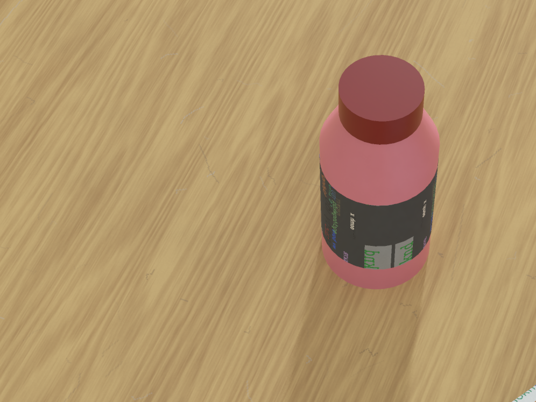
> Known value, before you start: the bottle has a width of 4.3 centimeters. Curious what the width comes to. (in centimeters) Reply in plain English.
It's 4.3 centimeters, as stated.
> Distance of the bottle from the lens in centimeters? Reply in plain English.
The camera is 46.1 centimeters from the bottle.
